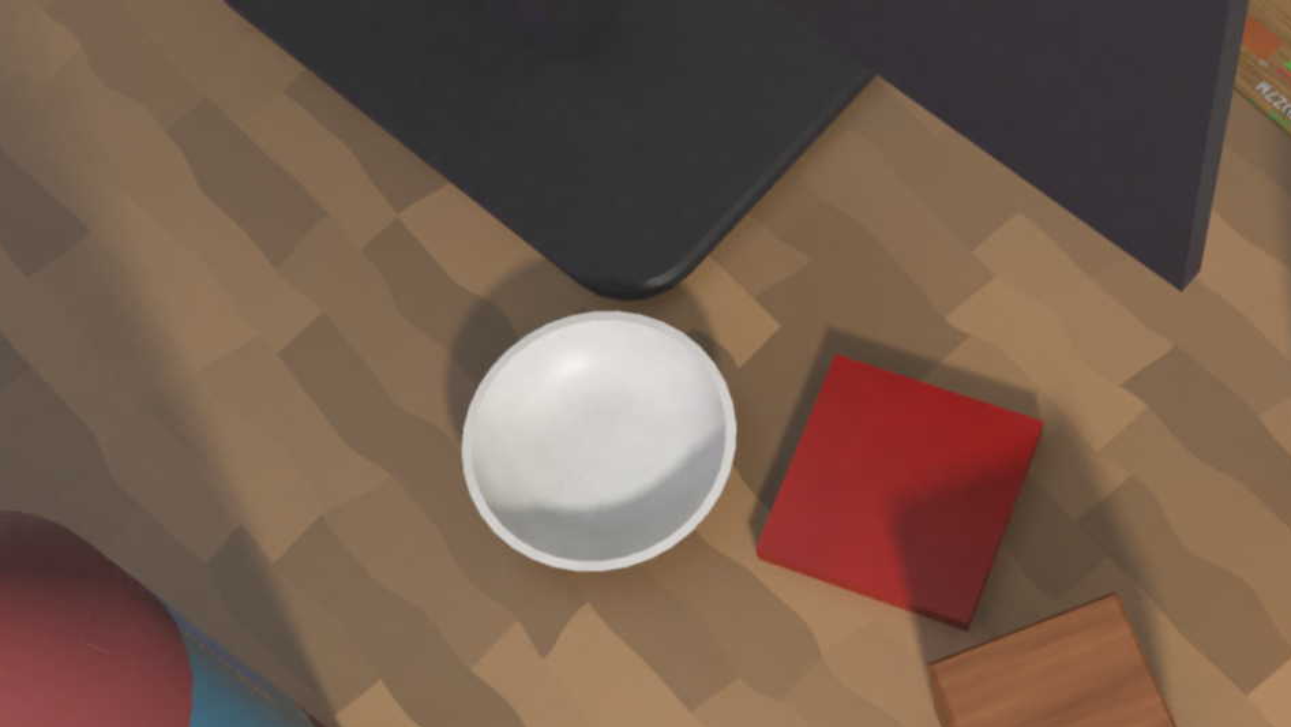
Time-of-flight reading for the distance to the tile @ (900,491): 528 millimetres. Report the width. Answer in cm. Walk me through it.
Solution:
Distance from the camera = 52.8 cm, as given
Edge pixels: (796, 453), (1007, 527)
Size in pixels = √((1007 - 796)² + (527 - 453)²) = 224 px
Focal length ≈ 2180 px
Actual size = distance from the camera × size in pixels / focal length = 52.8 × 224 / 2180 = 5.4 cm
